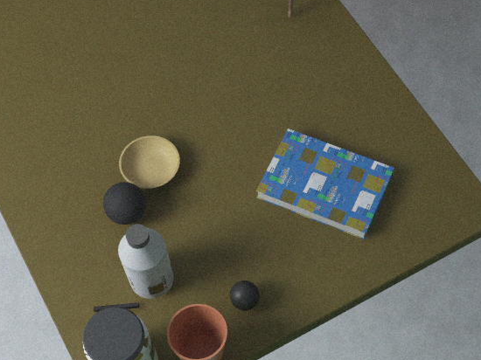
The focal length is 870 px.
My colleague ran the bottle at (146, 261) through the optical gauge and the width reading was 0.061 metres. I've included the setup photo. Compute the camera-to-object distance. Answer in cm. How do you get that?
Actual span = 6.1 cm (from the question)
Edge pixels: (124, 268), (167, 254)
Apparent span = √((167 - 124)² + (268 - 254)²) = 45 px
Distance = focal length · actual span / apparent span = 870 · 6.1 / 45 = 117.9 cm
